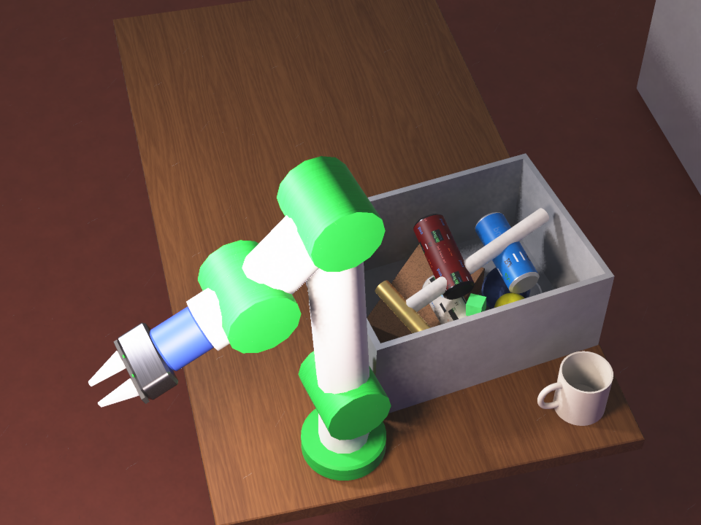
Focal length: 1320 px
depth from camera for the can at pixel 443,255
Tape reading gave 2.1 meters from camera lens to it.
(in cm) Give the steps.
Depth = 210.0 cm (from the question)
So the depth is 210.0 cm.
